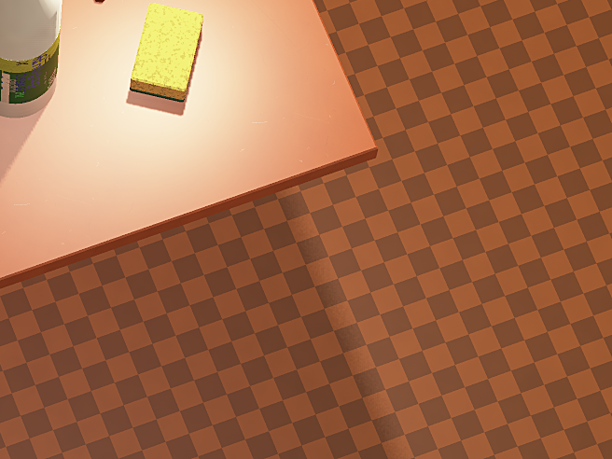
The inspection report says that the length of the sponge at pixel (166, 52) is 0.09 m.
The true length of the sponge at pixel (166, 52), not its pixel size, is 0.09 m.
